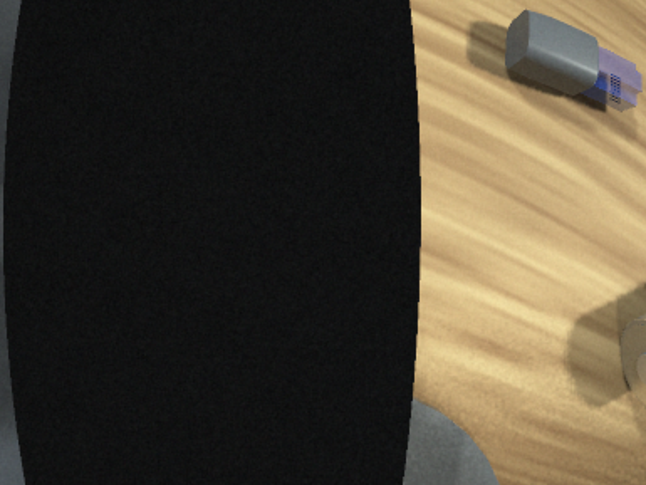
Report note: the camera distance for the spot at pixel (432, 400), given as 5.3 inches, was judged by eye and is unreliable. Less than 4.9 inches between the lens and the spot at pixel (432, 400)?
yes
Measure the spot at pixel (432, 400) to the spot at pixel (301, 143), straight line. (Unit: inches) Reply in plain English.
Roughly 4.4 inches.
